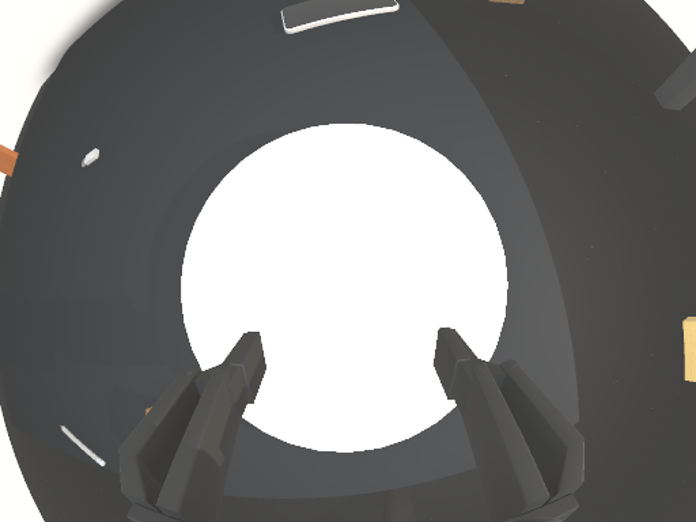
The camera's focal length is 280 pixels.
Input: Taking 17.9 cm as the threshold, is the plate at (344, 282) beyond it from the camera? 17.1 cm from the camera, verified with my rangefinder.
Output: no
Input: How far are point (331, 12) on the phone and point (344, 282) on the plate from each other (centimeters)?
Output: ~27.3 cm
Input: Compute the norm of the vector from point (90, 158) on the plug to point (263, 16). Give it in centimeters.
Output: ~27 cm
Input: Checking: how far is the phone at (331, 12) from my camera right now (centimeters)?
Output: ~21.5 cm
